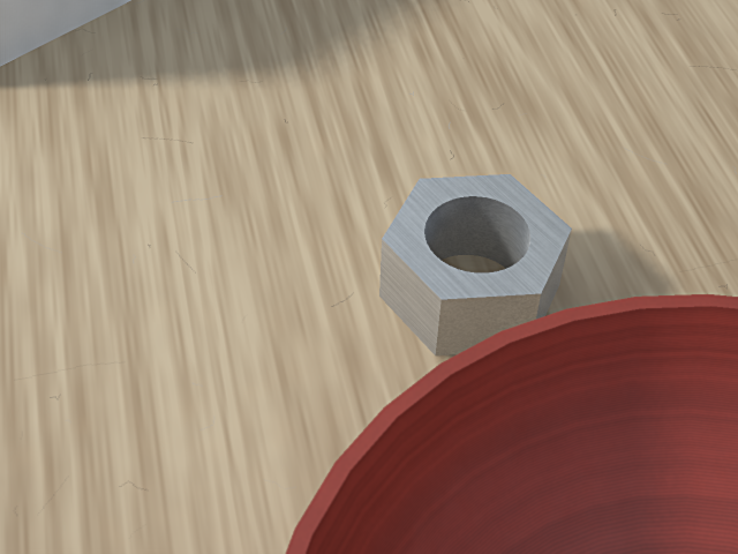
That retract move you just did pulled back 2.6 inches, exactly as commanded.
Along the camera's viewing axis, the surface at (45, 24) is 13.3 inches out.
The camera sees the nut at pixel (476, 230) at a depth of 11.1 inches.
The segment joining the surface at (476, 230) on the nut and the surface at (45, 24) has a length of 5.8 inches.
